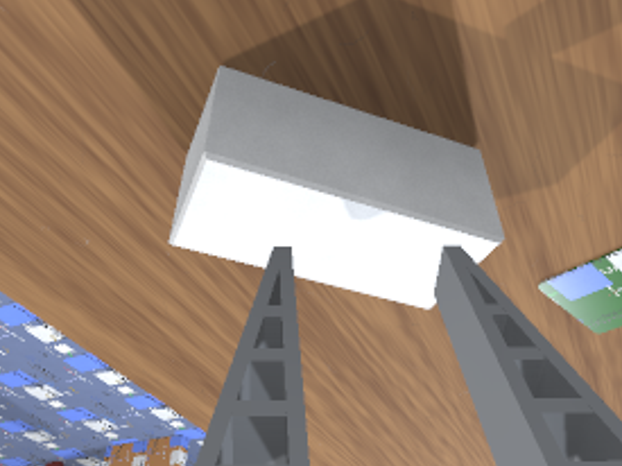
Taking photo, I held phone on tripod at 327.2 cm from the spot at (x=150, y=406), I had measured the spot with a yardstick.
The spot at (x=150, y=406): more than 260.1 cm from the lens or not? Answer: Yes.
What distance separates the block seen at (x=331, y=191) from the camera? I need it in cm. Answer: About 20.9 cm.
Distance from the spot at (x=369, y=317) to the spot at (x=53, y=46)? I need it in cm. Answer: About 23.9 cm.
